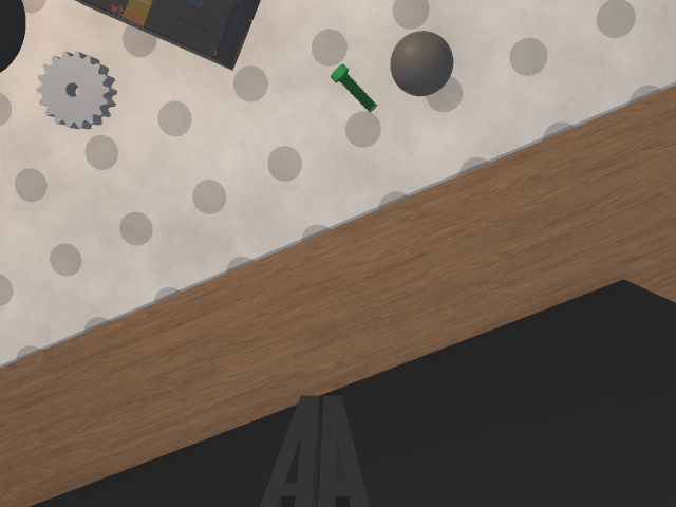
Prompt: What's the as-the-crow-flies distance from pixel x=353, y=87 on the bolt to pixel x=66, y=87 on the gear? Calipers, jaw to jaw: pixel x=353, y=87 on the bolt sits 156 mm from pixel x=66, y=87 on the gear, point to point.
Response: I'll go with the given 156 mm.

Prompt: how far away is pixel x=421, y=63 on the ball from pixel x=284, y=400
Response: Straight line: 772 mm.

